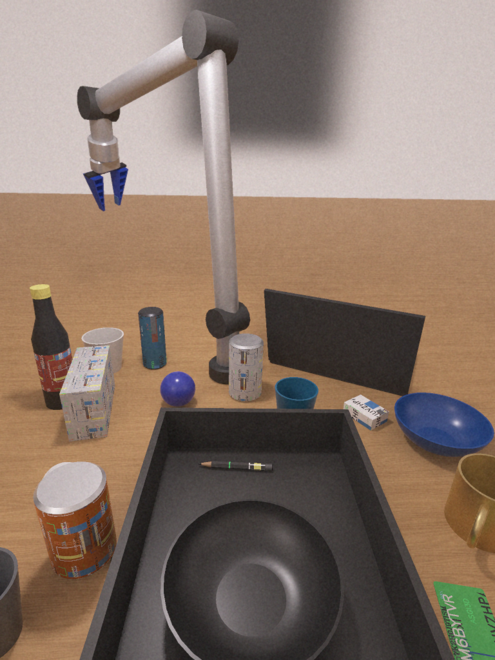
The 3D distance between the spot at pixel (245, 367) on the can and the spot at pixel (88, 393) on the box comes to 275 mm.
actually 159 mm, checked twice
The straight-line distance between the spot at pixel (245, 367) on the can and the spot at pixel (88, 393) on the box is 159 mm.
